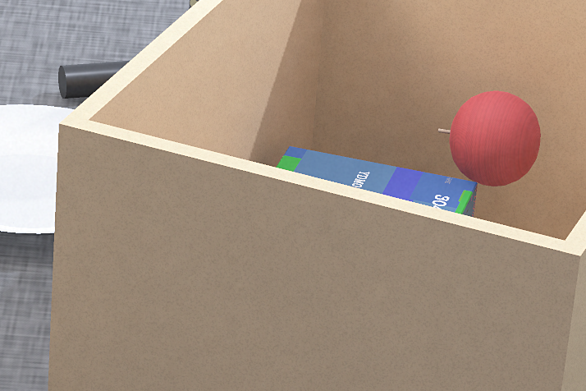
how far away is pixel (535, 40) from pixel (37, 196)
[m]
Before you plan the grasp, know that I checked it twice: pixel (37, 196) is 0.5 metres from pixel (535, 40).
0.5

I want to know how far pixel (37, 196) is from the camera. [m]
2.7

